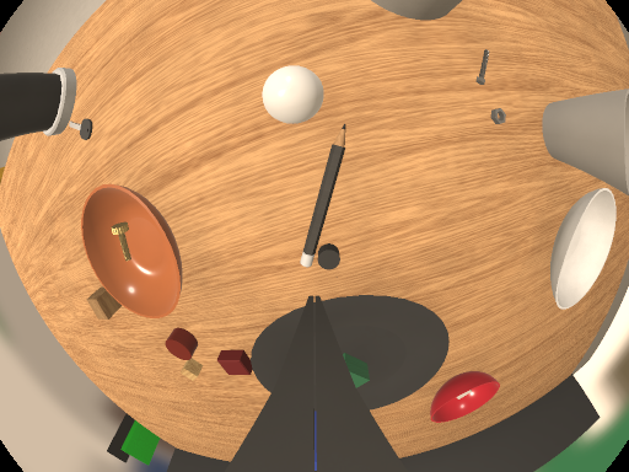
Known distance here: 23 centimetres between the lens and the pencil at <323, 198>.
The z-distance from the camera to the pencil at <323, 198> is 23 centimetres.
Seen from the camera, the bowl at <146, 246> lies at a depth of 27 centimetres.
